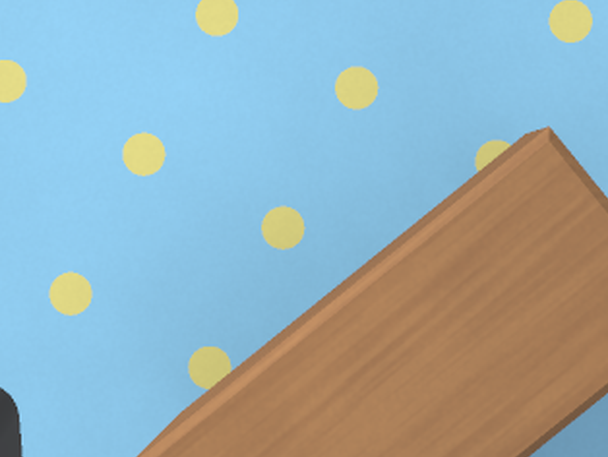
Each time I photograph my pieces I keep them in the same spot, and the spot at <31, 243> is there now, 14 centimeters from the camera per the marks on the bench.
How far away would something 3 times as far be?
42 centimeters
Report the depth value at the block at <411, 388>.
11 centimeters
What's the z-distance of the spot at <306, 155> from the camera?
14 centimeters
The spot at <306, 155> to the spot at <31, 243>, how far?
3 centimeters
